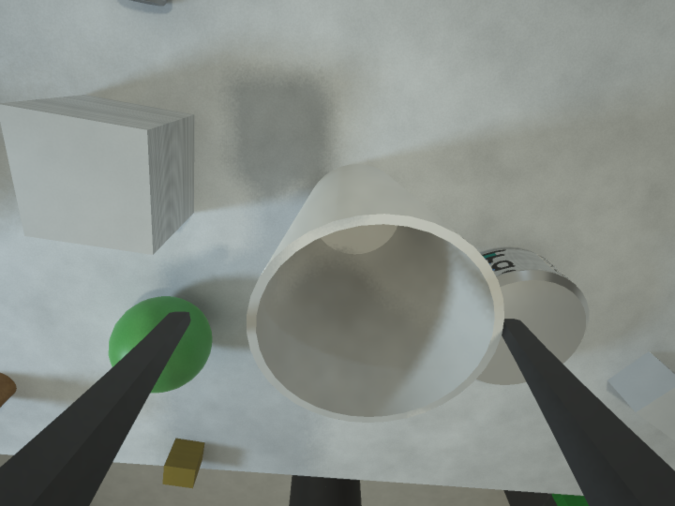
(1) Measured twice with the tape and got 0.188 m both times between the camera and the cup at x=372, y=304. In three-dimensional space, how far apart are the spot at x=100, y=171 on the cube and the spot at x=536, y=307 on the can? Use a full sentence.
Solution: The segment joining the spot at x=100, y=171 on the cube and the spot at x=536, y=307 on the can has a length of 0.226 m.
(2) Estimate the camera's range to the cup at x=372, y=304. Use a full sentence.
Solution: The cup at x=372, y=304 is at a depth of 0.188 m.
